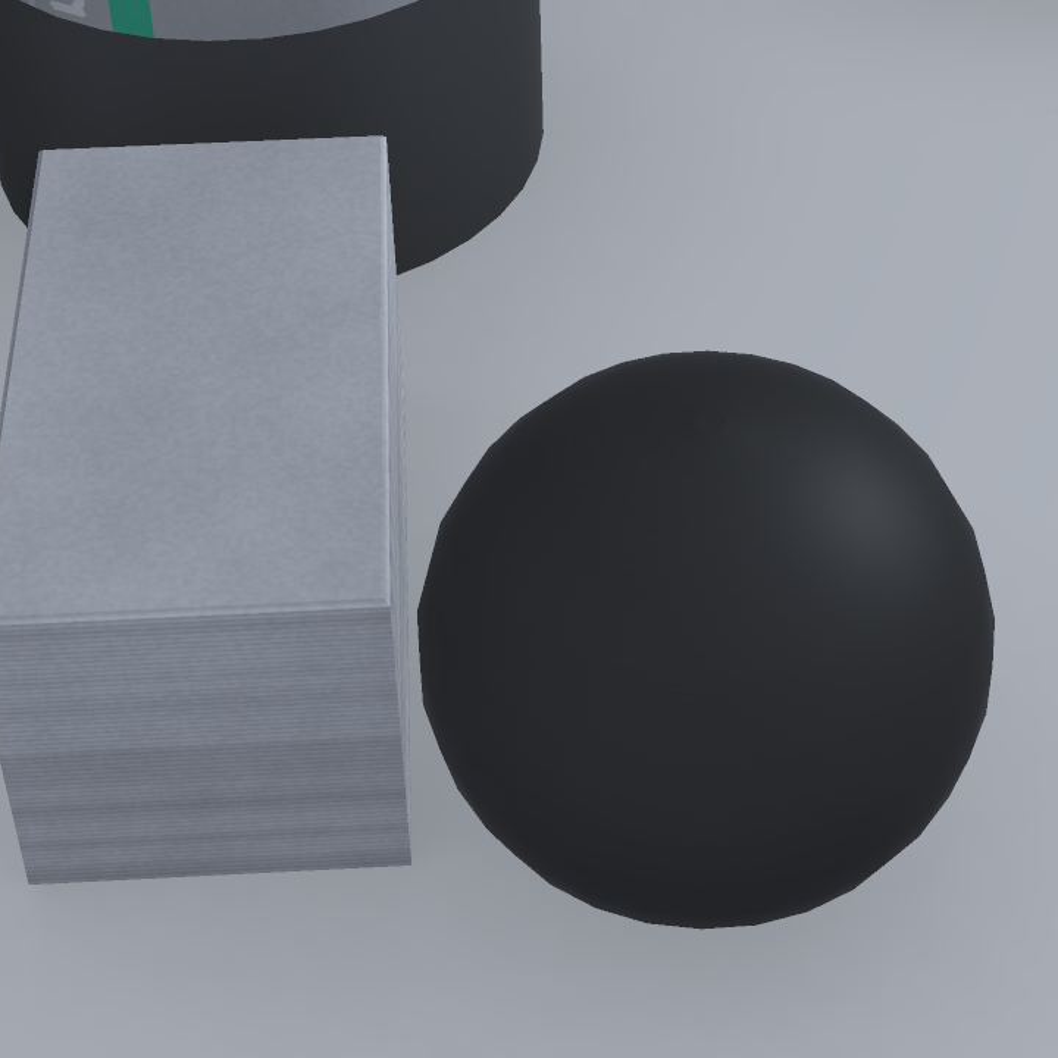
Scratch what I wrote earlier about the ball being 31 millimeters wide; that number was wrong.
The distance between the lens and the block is 270 millimeters.
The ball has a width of 54 millimeters.
